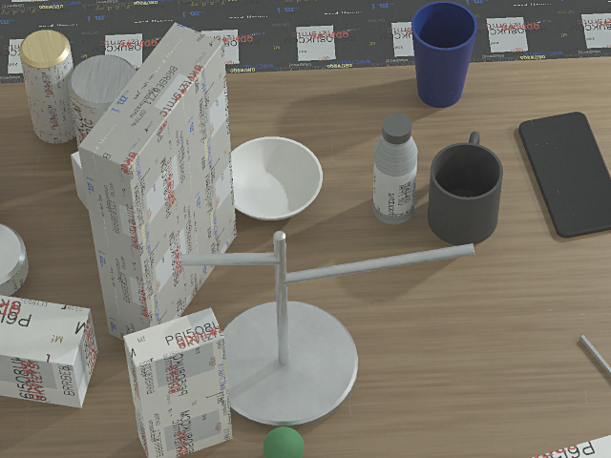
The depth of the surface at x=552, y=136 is 2.13 metres.
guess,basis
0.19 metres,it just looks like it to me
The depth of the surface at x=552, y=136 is 2.13 metres.
